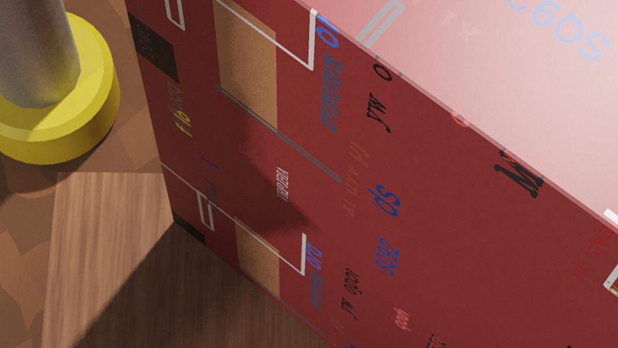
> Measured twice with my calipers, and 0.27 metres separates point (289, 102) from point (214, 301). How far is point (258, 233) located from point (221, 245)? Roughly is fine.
0.07 metres.
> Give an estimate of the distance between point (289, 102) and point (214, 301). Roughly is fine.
0.27 metres.
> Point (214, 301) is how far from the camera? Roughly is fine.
0.72 metres.
